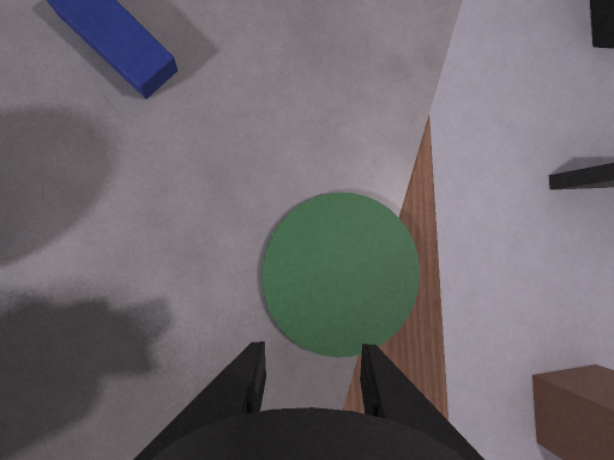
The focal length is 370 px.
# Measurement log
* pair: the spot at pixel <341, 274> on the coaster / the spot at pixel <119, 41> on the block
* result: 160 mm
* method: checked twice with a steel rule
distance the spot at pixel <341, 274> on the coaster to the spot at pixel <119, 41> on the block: 160 mm.
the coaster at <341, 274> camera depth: 210 mm.
